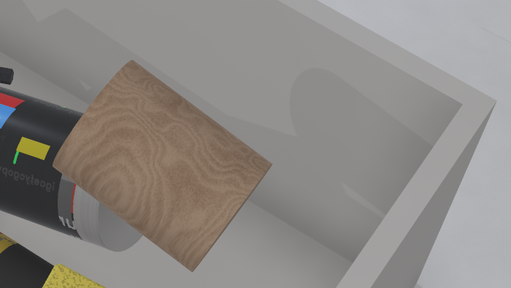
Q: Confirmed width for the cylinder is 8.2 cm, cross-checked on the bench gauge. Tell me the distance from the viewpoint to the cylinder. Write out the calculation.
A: Real span = 8.2 cm (from the question)
Edges: (87, 109), (232, 218)
Apparent span = √((232 − 87)² + (218 − 109)²) = 181 px
Focal length ≈ 1810 px
Depth = focal length × real span ÷ apparent span = 1810 × 8.2 ÷ 181 = 82.0 cm
